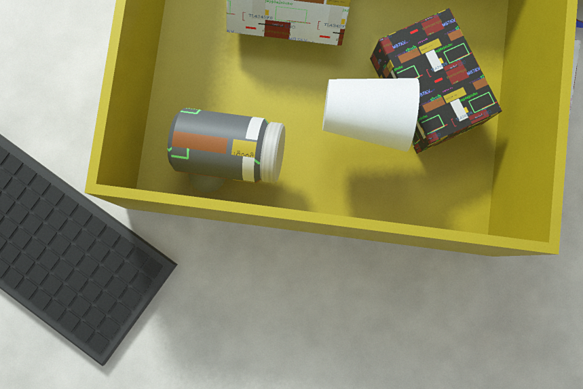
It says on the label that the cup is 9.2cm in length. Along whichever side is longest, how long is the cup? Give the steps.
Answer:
Actual span ≈ 9.2 cm, as given
Answer: 9.2 cm
